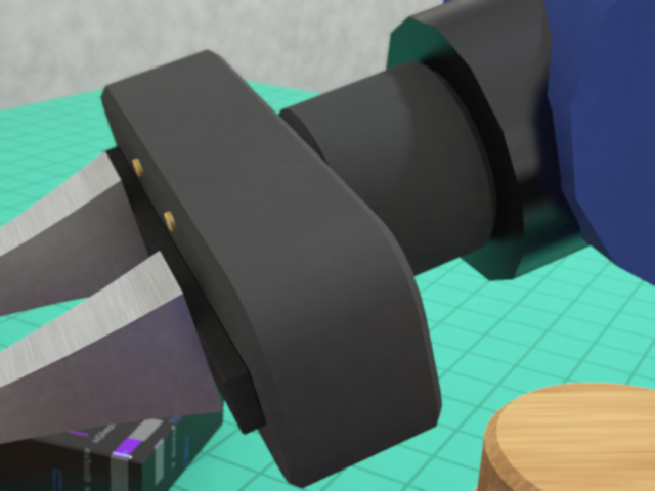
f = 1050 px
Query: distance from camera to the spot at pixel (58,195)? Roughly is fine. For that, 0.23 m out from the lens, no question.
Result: 0.23 m.
